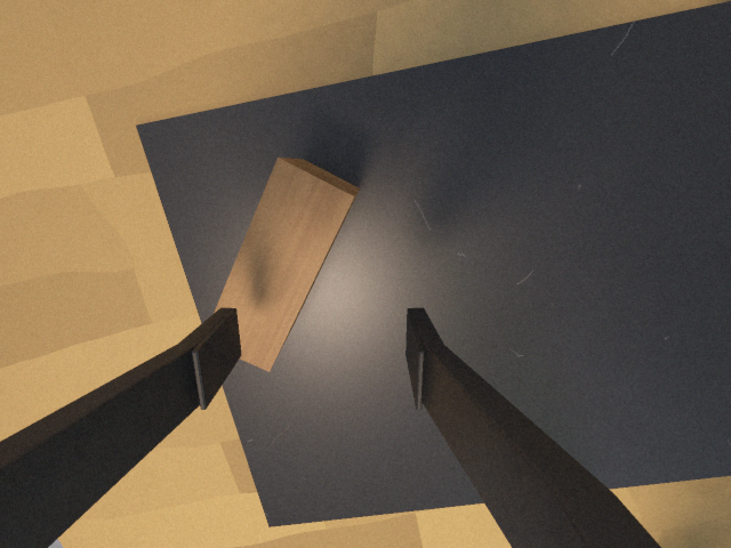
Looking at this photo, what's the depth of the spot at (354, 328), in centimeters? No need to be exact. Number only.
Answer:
23
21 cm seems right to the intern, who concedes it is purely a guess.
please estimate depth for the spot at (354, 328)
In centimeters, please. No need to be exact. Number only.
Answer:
23
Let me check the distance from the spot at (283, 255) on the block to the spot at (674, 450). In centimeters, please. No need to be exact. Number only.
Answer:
29
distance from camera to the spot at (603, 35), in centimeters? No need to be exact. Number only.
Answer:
18
